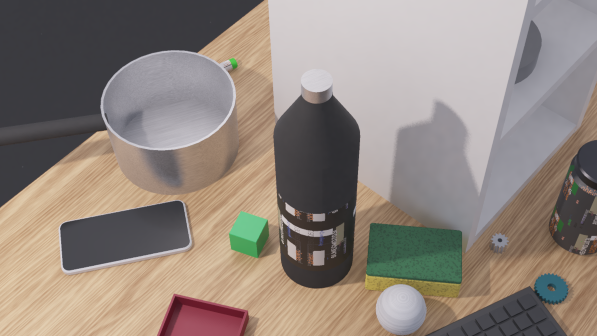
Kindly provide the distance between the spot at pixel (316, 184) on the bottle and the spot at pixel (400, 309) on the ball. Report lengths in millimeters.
188 millimetres
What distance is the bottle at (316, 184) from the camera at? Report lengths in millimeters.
869 millimetres
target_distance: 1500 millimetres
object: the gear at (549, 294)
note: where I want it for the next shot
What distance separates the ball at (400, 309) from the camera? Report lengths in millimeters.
954 millimetres
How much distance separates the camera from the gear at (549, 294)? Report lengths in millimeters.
1014 millimetres
